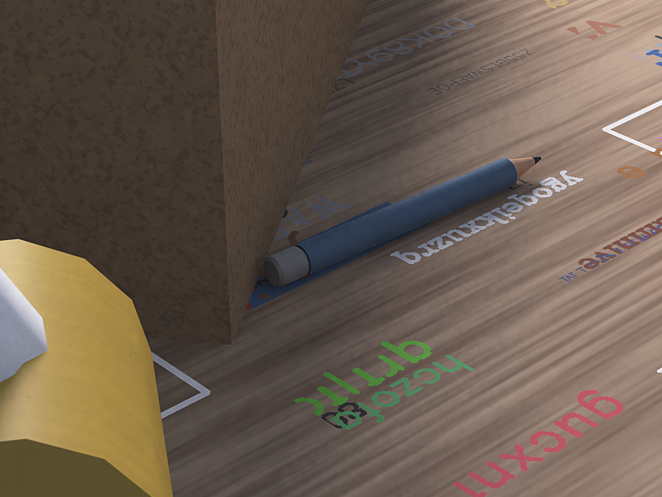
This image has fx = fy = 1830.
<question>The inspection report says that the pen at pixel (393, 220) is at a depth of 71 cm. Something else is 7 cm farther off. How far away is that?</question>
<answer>78 cm</answer>
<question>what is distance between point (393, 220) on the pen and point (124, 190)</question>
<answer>roughly 12.5 cm</answer>
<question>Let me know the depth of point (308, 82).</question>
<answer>roughly 76.7 cm</answer>
